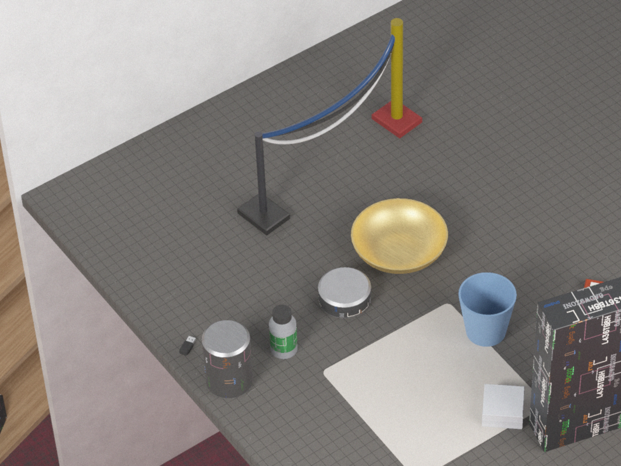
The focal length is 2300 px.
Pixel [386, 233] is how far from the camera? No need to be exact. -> 3.8 metres.
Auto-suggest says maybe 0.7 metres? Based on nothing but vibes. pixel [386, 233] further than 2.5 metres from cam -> Yes.
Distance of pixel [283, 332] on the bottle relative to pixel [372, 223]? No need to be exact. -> 0.3 metres.
